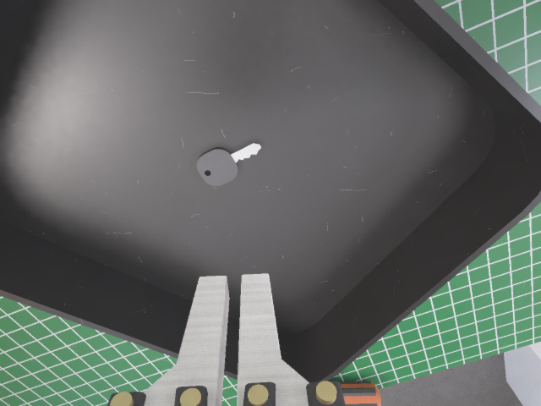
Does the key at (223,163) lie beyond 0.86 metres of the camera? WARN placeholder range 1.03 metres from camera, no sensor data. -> No.
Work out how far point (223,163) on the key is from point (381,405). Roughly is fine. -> Around 2.11 metres.
